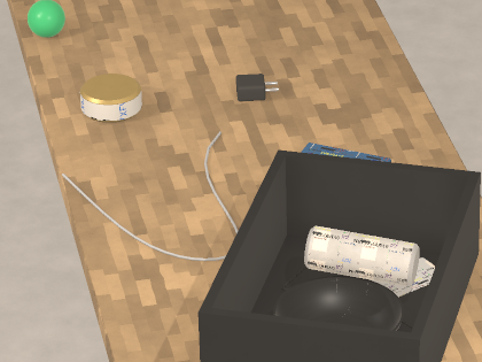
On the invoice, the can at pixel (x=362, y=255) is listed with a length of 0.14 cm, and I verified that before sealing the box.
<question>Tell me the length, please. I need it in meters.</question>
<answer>I think there's been a mix-up: it looks like 0.14 metres, not 0.14 cm.</answer>
